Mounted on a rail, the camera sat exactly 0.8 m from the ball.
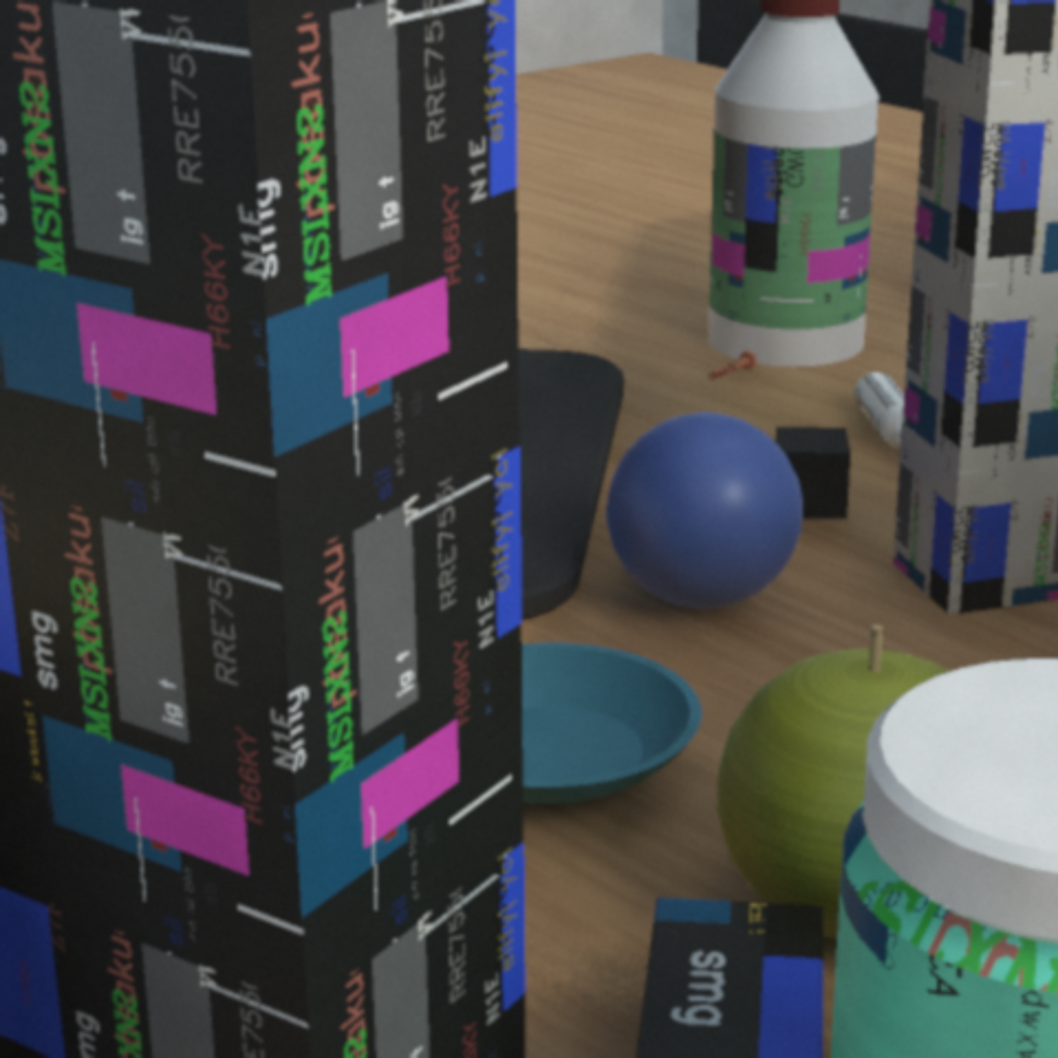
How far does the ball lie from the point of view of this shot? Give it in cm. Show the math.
Distance from the camera = 80.0 cm (your figure)
So the depth is 80.0 cm.
